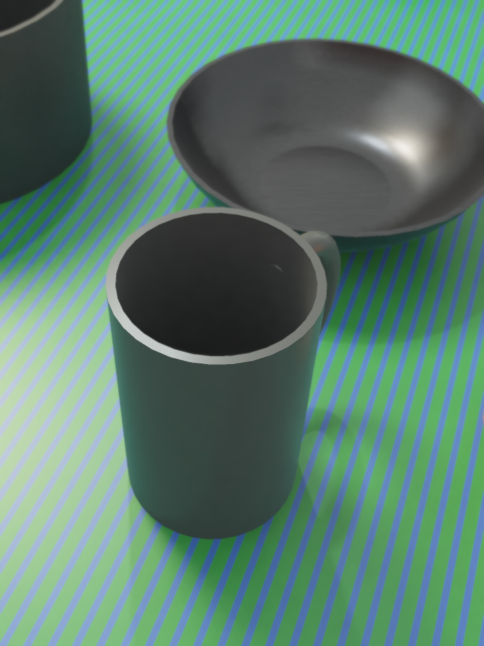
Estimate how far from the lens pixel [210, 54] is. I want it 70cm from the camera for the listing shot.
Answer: Seen from the camera, pixel [210, 54] lies at a depth of 55.8cm.
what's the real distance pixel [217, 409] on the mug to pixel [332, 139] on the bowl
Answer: Taking depth into account, pixel [217, 409] on the mug and pixel [332, 139] on the bowl are 28cm apart.
